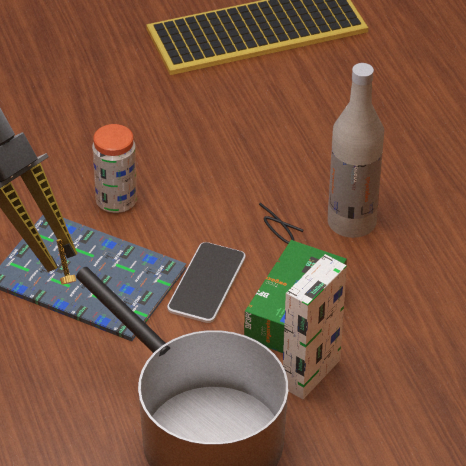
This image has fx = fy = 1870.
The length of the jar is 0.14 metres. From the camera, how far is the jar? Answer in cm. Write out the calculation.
Real size ≈ 14.0 cm (as stated)
Opposite edges: (112, 124), (116, 212)
Size in pixels = √((116 − 112)² + (212 − 124)²) = 88 px
Distance from the camera = focal length × real size / size in pixels = 1870 × 14.0 / 88 = 297.5 cm
